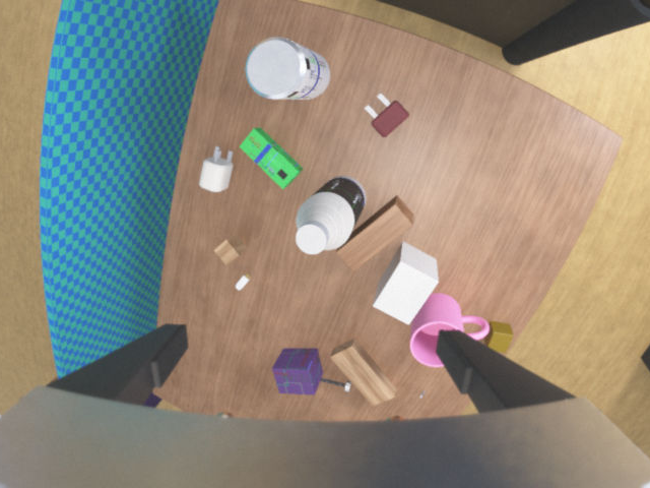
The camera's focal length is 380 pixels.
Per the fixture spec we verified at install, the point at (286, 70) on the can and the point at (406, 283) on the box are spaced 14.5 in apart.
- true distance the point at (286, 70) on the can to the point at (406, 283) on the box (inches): 14.5
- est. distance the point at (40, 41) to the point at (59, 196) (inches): 87.4
